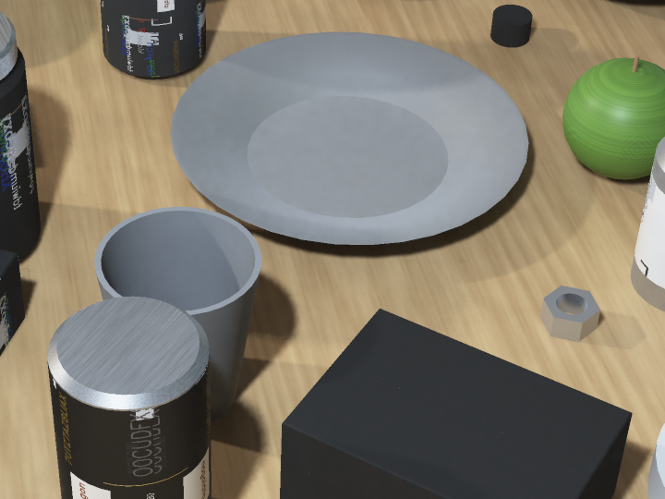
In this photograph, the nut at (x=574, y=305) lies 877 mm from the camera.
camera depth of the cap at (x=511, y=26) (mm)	1061
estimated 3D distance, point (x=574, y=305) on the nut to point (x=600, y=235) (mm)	69
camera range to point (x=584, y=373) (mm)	847
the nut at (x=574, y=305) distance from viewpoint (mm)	877
